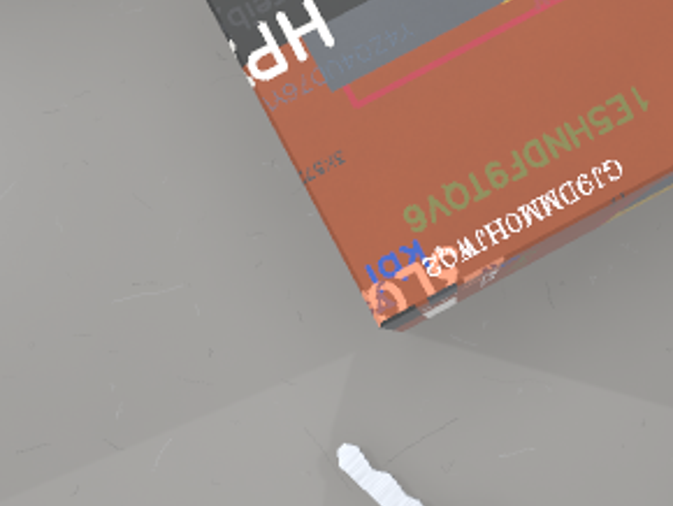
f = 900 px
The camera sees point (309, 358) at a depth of 0.232 m.
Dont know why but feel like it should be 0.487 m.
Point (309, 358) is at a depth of 0.232 m.
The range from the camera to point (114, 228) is 0.242 m.
